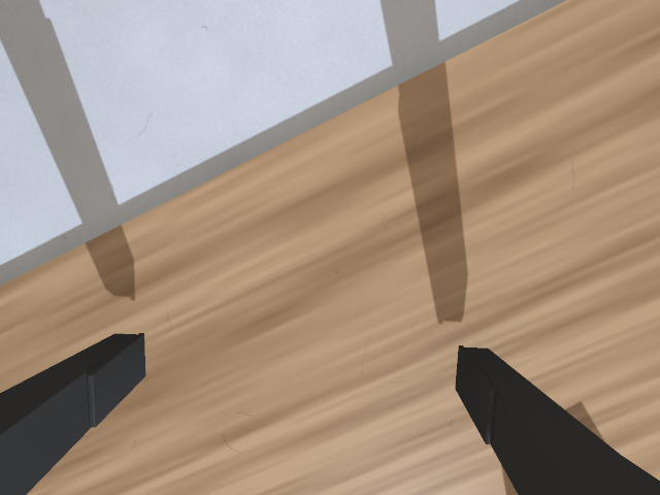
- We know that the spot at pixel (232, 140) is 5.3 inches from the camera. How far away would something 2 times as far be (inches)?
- 10.6 inches
